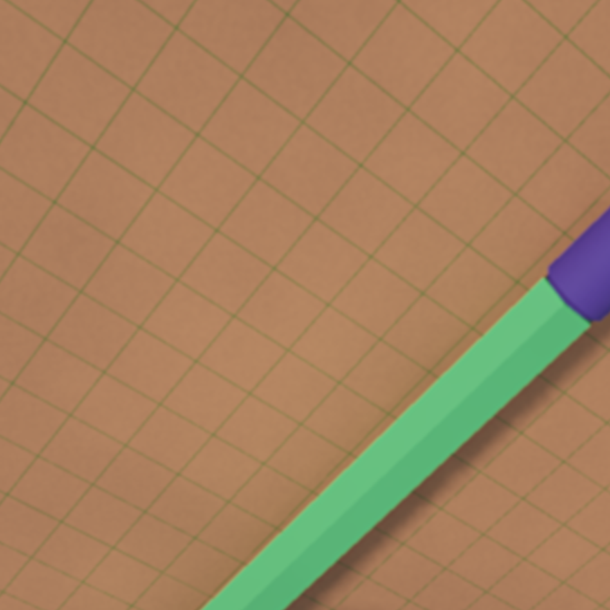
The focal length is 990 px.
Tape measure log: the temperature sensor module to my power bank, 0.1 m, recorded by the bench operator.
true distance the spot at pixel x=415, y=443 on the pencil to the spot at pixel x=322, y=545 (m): 0.023
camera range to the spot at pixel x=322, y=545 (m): 0.15
